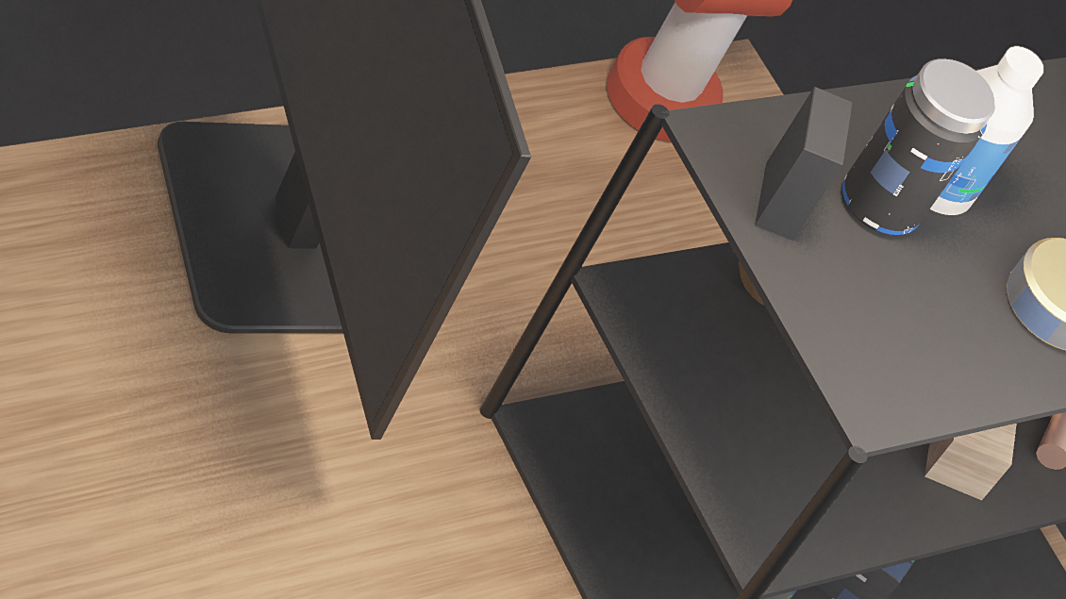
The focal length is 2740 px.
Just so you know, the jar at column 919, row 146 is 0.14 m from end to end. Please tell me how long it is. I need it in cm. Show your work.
True size: about 14.0 cm (from the question)
No estimate is needed, so the answer is 14.0 cm.
